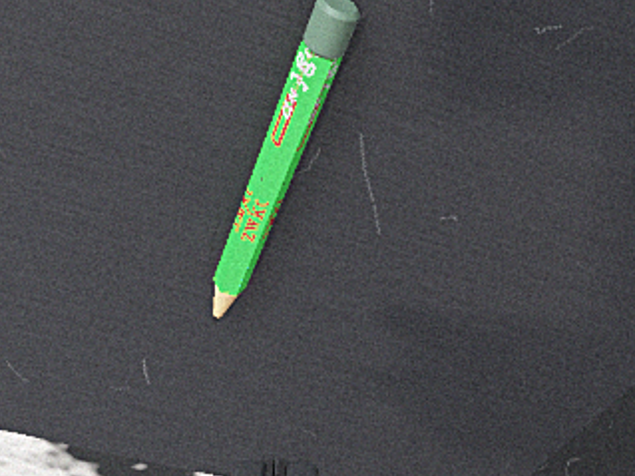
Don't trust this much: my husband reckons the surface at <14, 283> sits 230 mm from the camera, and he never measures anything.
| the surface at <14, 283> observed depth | 222 mm. |
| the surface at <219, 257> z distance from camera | 210 mm. |
